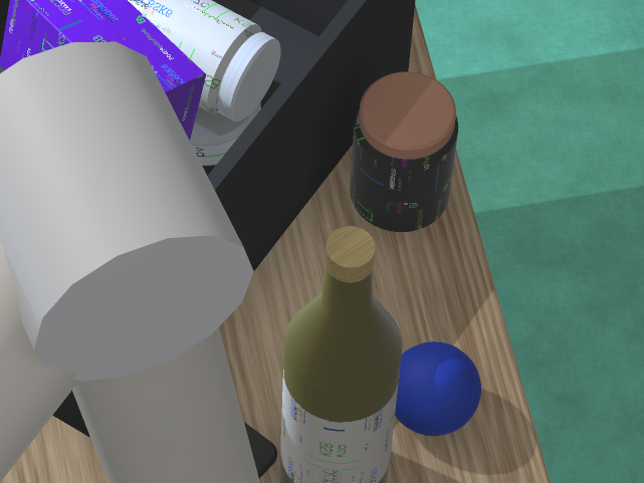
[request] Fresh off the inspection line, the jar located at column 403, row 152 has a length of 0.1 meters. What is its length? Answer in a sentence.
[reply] The span of the jar located at column 403, row 152 along its longest direction is 0.1 meters.
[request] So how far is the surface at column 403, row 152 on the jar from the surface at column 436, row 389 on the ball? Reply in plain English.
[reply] Straight-line distance, the surface at column 403, row 152 on the jar to the surface at column 436, row 389 on the ball: 0.14 meters.
